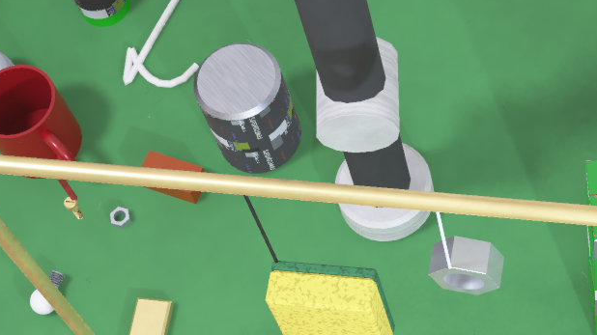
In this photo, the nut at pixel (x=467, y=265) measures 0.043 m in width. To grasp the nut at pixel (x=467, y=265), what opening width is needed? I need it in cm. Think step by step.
Actual span = 4.3 cm (your figure)
So the width is 4.3 cm.
